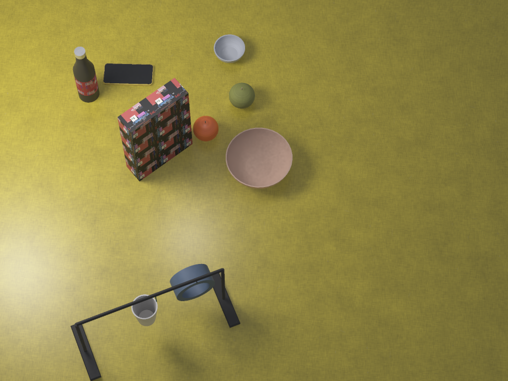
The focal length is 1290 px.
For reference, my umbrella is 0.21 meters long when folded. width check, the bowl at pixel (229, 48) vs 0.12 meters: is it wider No
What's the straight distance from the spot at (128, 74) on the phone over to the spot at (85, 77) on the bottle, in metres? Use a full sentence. As the crow flies, the spot at (128, 74) on the phone to the spot at (85, 77) on the bottle is 0.19 meters.
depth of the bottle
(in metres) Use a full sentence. Measured from the camera, the bottle is 3.56 meters away.
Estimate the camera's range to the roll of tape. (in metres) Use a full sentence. The depth of the roll of tape is 3.34 meters.
